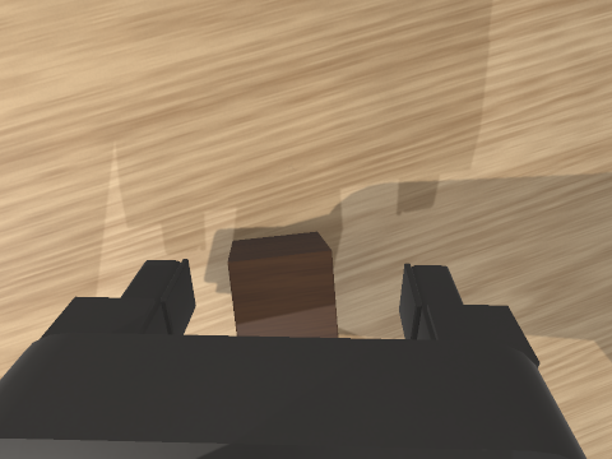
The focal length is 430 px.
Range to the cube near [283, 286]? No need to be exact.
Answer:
around 14 centimetres
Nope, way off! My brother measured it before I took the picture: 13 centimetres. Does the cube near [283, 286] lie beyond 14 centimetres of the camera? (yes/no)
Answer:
no
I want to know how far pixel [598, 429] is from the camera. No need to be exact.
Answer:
around 19 centimetres
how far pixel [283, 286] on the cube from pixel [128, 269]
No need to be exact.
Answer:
around 6 centimetres
